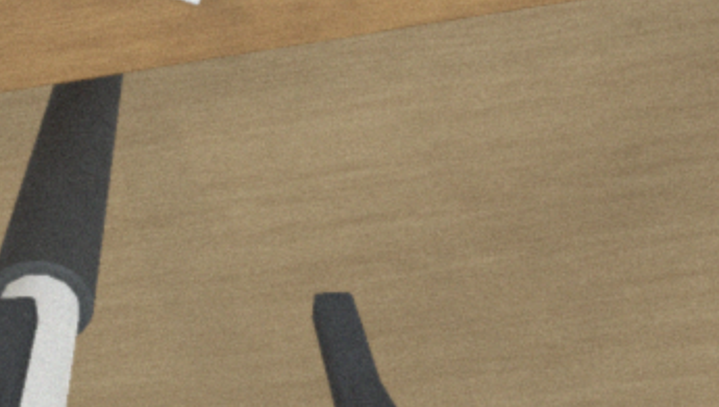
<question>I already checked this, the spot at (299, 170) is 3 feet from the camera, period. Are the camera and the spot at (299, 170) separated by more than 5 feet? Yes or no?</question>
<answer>no</answer>
